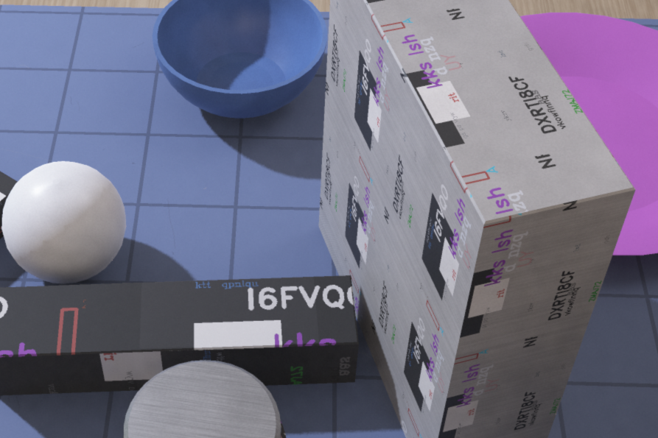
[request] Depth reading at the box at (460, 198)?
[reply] Approximately 43.6 cm.
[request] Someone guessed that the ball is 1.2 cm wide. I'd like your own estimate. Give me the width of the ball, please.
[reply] Approximately 6.4 cm.
